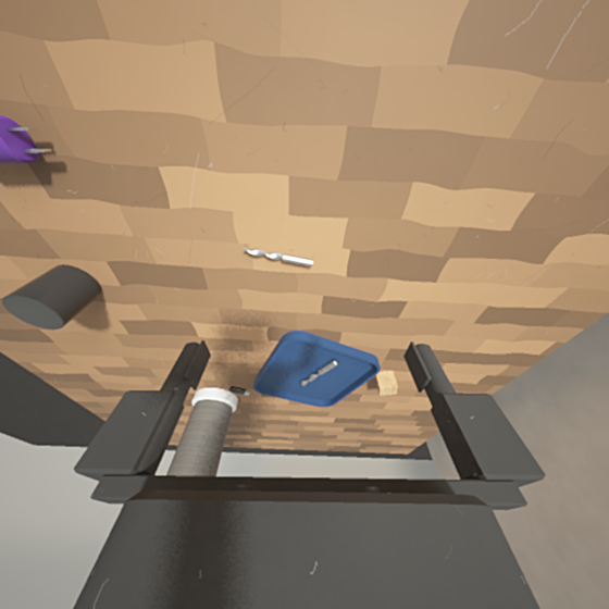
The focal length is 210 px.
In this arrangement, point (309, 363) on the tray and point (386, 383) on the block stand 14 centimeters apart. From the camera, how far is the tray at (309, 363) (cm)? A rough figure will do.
37

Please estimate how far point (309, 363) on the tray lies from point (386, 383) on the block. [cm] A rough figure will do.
14

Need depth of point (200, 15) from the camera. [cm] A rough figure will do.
13

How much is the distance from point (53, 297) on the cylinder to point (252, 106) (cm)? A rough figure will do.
27

